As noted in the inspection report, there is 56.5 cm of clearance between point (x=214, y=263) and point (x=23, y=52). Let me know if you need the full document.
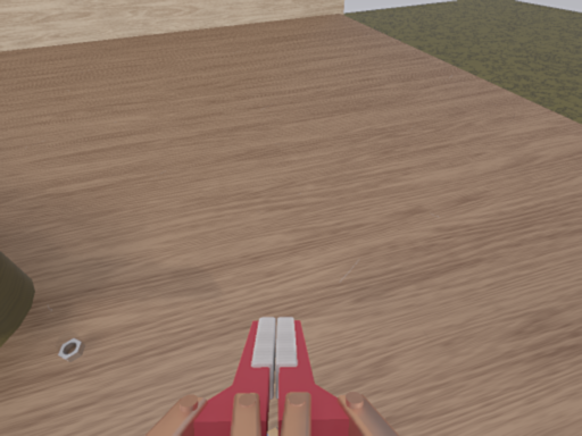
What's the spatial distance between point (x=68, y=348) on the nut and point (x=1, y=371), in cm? Around 2.4 cm.
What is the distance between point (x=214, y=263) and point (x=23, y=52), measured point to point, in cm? 56.5 cm.
